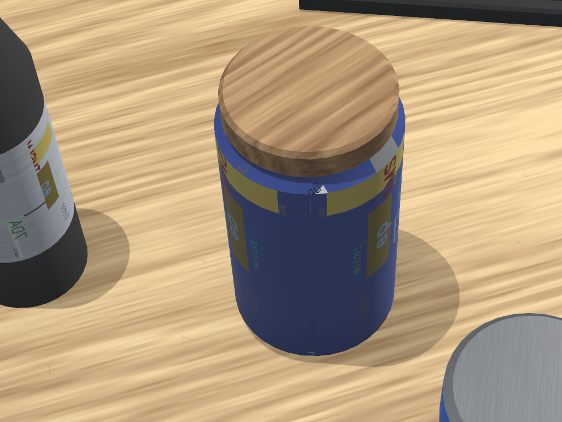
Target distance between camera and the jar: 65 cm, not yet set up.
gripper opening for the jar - 7.7 cm
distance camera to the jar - 46.7 cm
